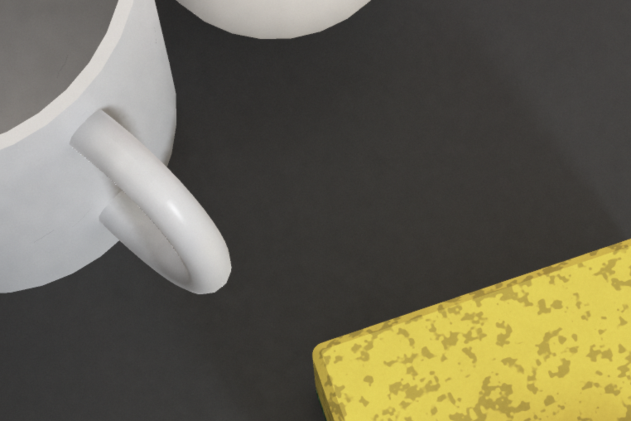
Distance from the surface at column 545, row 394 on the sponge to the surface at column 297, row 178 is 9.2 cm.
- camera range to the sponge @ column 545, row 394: 50.6 cm
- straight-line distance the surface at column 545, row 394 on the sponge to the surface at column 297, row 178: 9.2 cm
